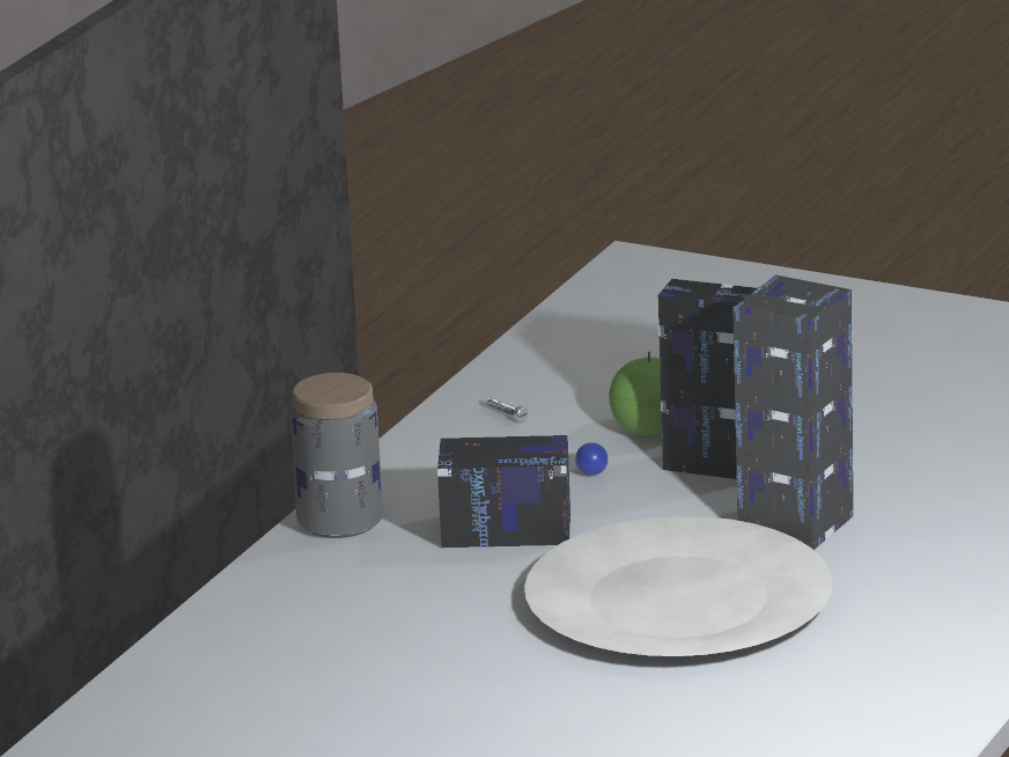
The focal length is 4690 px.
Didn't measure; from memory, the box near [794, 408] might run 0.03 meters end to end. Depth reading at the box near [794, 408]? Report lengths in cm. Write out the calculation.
Physical size ≈ 22.8 cm
Edge pixels: (792, 278), (795, 537)
Apparent size = √((795 - 792)² + (537 - 278)²) = 259 px
Distance = focal length · physical size / apparent size = 4690 · 22.8 / 259 = 412.9 cm
